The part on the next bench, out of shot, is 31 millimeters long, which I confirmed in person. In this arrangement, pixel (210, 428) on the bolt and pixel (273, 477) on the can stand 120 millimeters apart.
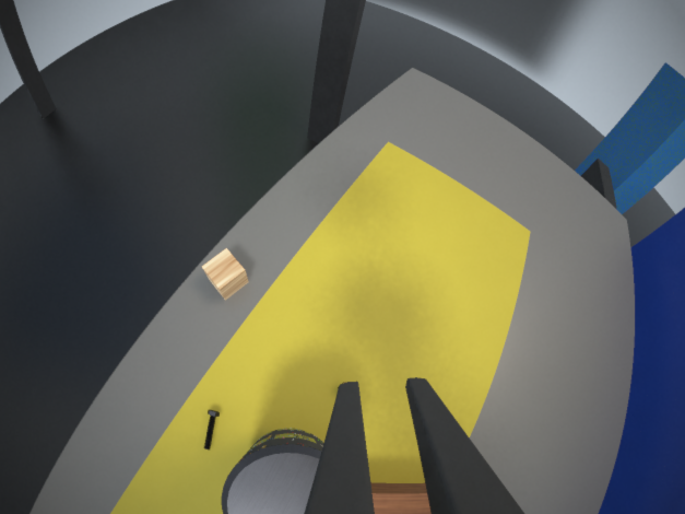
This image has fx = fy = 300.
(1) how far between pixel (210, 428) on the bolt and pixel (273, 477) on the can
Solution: It's 120 millimeters.
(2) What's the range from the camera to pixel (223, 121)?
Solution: It's 1640 millimeters away.
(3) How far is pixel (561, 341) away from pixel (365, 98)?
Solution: Straight line: 2069 millimeters.
